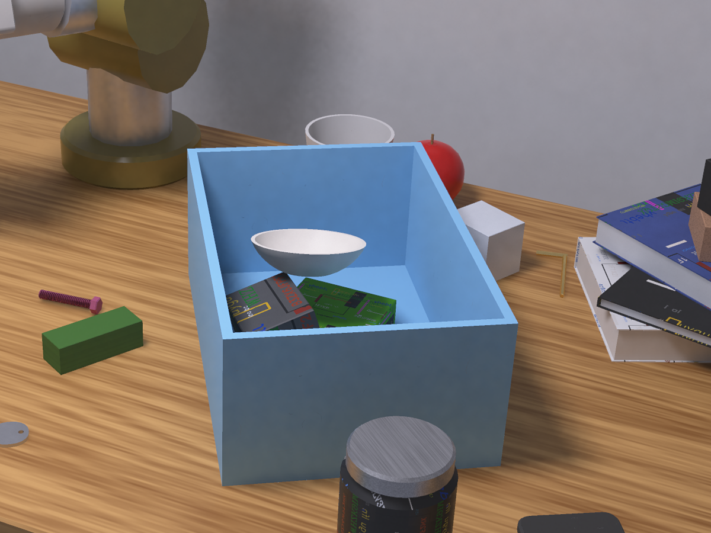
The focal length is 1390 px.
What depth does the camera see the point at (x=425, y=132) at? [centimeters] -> 169.3 centimetres
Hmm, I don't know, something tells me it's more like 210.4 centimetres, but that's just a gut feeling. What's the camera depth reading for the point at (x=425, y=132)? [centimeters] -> 169.3 centimetres
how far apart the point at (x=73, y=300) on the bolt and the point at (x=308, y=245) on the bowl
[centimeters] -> 20.3 centimetres
